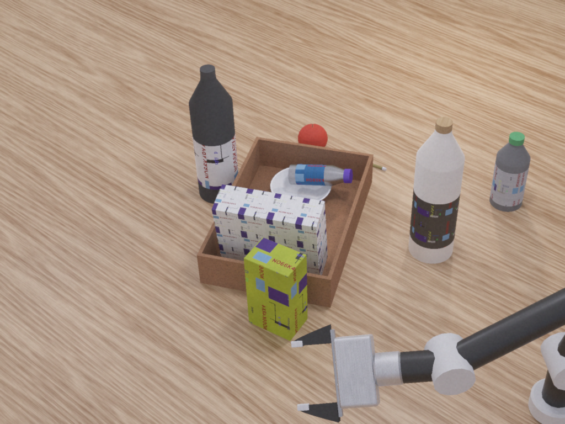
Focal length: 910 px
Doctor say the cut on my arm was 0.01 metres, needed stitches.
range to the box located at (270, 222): 1.65 metres.
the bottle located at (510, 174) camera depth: 1.83 metres.
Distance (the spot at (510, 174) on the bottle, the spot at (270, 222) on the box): 0.52 metres.
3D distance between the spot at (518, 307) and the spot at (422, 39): 0.96 metres.
